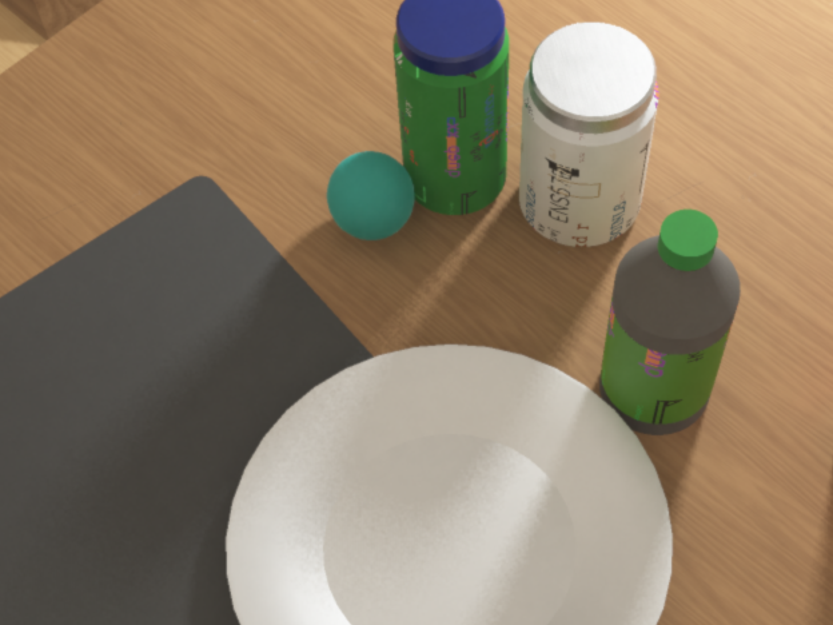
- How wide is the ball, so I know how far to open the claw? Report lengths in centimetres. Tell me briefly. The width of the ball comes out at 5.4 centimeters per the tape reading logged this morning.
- You said it's 5.4 centimeters.
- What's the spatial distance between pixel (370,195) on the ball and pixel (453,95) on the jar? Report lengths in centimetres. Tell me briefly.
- 9.1 centimeters
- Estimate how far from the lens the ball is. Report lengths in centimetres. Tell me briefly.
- The depth is 87.3 centimeters.
